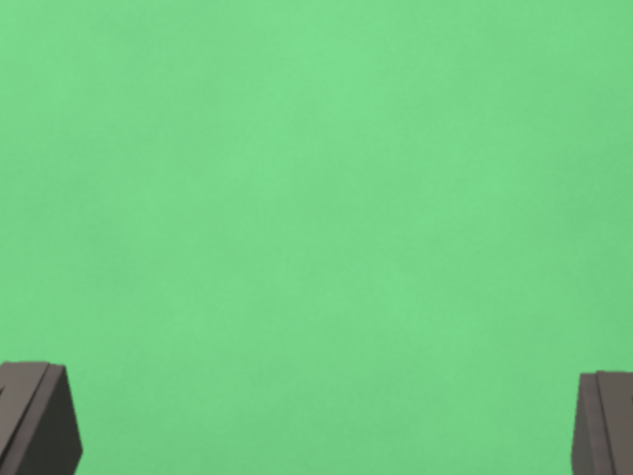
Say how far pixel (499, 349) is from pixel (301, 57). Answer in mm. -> 71
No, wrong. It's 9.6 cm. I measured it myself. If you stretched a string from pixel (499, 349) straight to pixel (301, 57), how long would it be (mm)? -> 96
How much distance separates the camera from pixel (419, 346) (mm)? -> 264
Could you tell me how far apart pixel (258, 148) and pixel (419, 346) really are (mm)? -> 68
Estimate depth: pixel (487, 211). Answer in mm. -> 272
